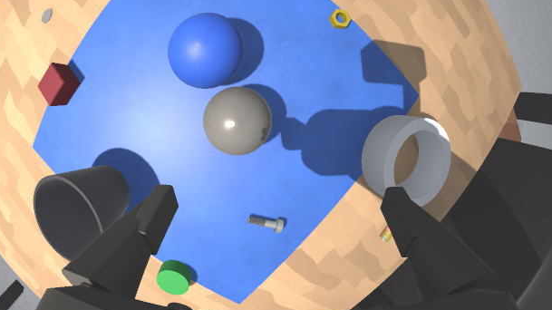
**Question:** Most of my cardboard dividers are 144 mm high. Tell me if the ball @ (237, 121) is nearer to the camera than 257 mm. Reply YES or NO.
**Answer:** YES

